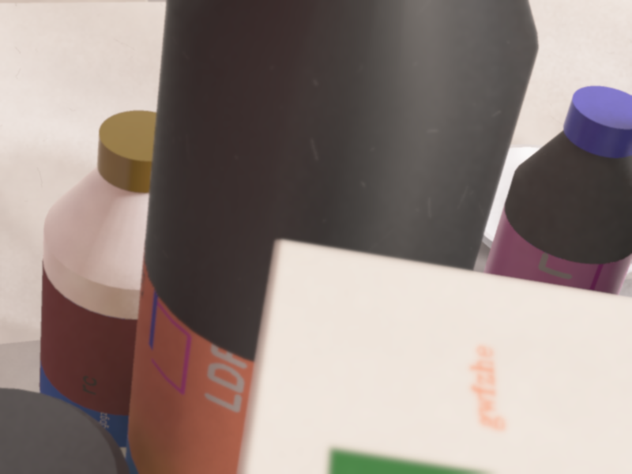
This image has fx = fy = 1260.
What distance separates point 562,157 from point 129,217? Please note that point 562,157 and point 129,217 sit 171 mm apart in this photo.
171 mm
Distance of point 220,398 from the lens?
~321 mm
